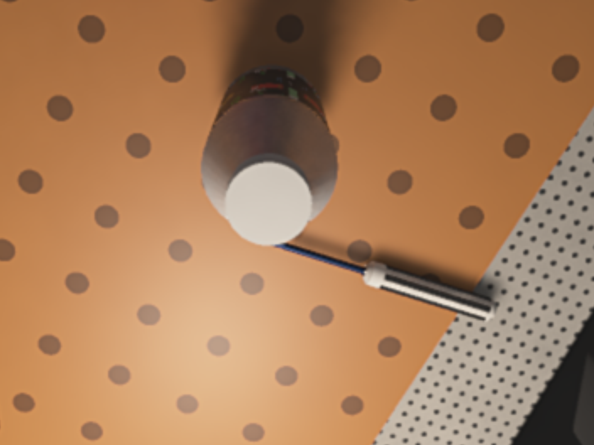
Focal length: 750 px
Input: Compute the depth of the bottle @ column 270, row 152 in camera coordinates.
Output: Around 27.3 centimeters
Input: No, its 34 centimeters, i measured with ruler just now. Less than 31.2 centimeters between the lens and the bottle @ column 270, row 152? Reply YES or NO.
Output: NO
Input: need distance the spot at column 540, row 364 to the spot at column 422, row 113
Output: Around 21.6 centimeters
